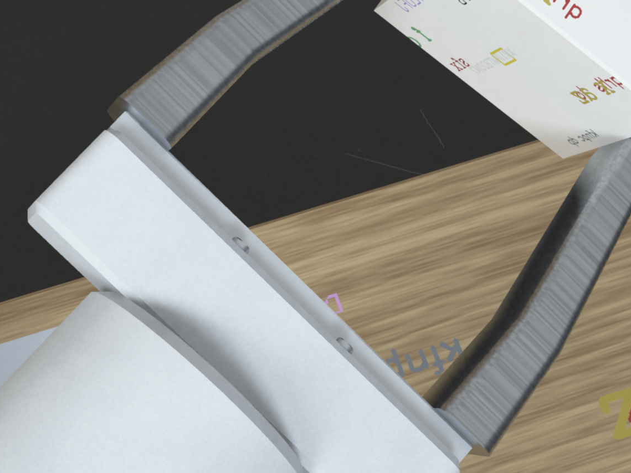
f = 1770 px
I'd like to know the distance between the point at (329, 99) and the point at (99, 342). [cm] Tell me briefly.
Estimated: 101.6 cm.
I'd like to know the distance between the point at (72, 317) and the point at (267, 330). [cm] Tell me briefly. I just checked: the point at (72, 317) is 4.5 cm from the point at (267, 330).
4.5 cm
